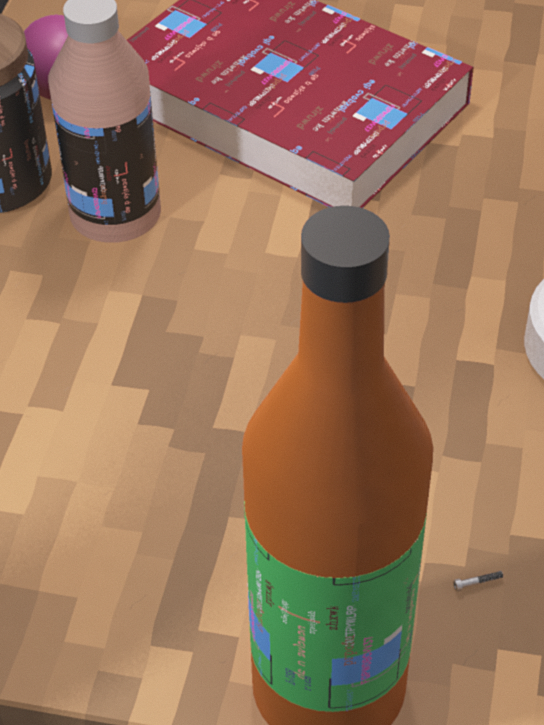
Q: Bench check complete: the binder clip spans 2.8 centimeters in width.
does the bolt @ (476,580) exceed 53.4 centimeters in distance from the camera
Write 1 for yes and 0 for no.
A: 1
